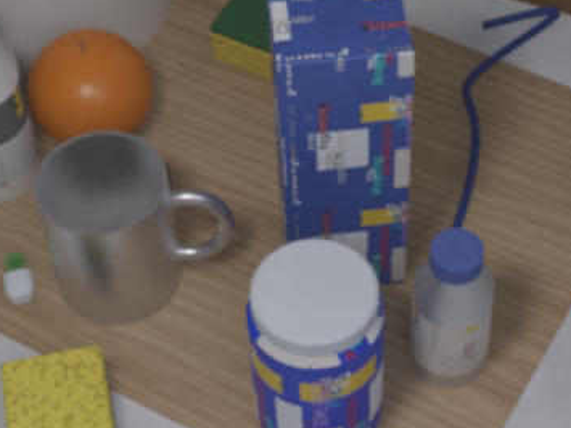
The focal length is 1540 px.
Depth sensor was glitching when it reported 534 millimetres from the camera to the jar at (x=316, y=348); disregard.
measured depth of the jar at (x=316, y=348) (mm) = 798
